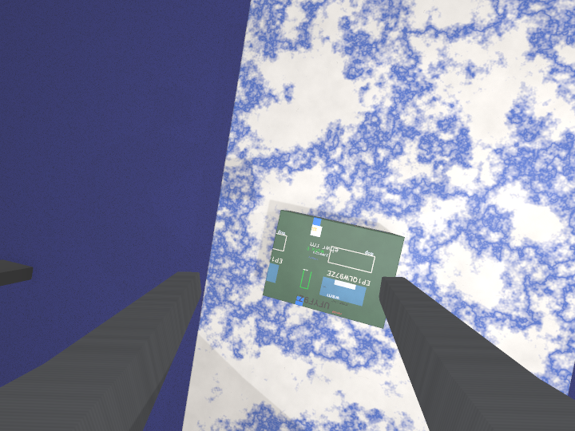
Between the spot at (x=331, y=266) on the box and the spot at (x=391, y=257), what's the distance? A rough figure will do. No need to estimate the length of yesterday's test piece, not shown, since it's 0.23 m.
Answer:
0.07 m.
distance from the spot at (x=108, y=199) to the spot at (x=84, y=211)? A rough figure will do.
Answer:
0.17 m.
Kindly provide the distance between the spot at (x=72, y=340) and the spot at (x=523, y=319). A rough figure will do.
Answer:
2.09 m.
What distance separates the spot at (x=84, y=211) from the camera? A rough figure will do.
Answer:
1.59 m.
